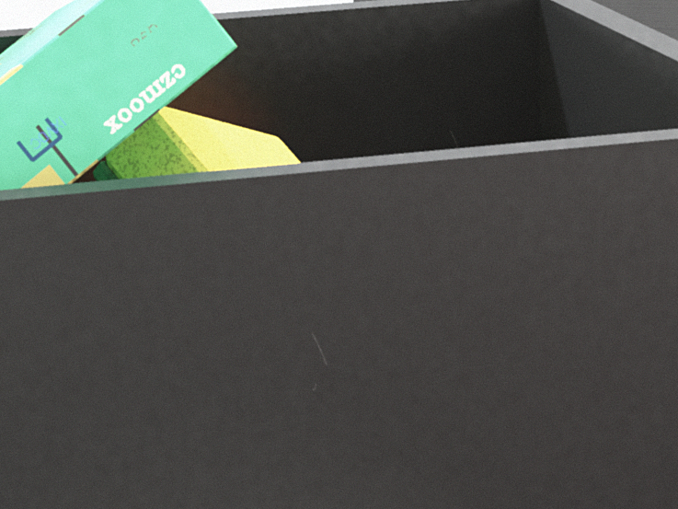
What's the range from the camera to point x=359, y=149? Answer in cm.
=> I'd say 129.6 cm.
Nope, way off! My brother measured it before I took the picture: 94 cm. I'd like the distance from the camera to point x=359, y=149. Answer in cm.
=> It's 94 cm.
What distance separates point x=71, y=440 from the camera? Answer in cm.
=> Depth: 74.6 cm.
